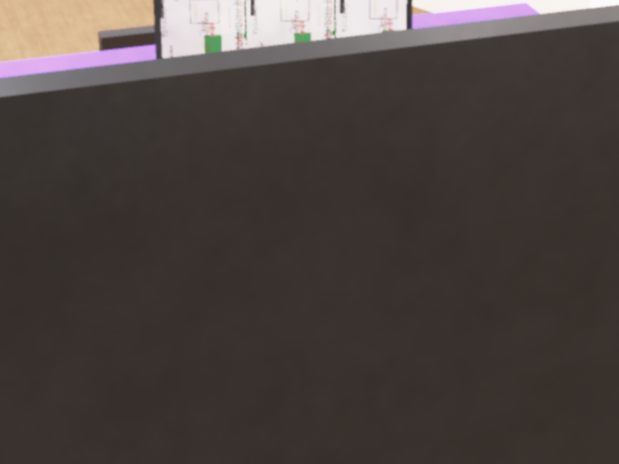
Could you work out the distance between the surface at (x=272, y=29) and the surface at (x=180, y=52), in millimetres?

The segment joining the surface at (x=272, y=29) and the surface at (x=180, y=52) has a length of 131 millimetres.

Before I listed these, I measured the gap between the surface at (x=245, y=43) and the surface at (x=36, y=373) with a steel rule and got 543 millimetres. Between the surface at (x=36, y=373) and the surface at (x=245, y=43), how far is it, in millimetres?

In the real scene, the surface at (x=245, y=43) and the surface at (x=36, y=373) are separated by 543 millimetres, point to point.

